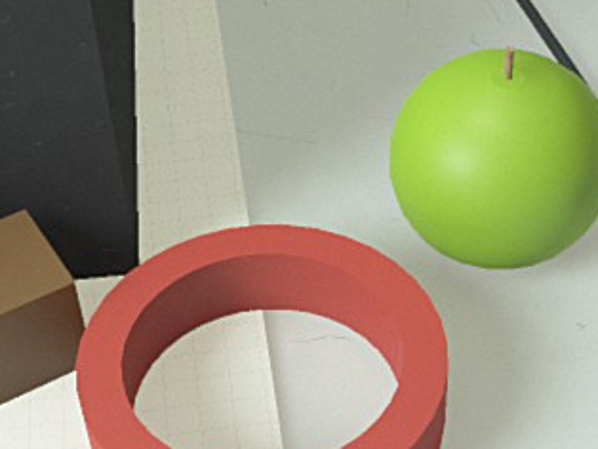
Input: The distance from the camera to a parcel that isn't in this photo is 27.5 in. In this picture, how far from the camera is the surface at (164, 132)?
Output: 18.7 in, roughly.
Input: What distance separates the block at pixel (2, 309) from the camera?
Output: 14.7 in or so.
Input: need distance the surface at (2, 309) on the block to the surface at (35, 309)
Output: The distance is about 0.4 in.
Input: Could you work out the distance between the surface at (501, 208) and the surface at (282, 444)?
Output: Roughly 3.6 in in a straight line.
